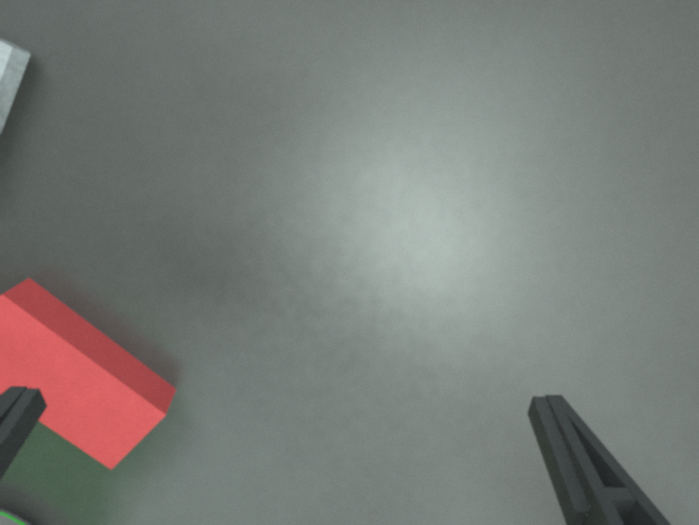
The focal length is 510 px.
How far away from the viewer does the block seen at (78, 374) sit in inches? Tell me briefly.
4.7 inches from the camera.
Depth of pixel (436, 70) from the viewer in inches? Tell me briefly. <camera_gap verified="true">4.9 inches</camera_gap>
4.9 inches, as you mentioned.
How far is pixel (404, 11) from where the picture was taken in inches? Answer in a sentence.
That's 4.7 inches.
